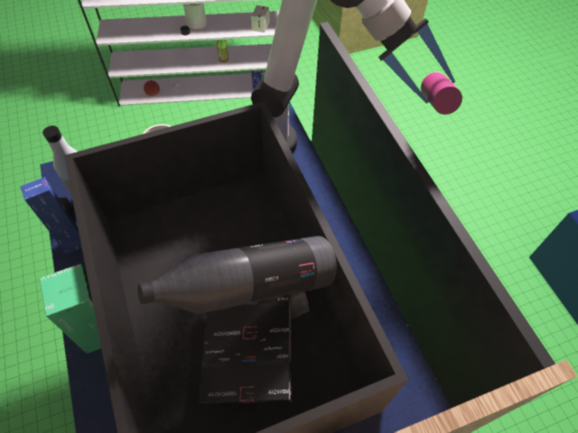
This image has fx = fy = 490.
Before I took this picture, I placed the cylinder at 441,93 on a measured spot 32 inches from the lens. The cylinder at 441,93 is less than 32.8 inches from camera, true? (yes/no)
Yes
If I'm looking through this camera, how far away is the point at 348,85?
41.5 inches
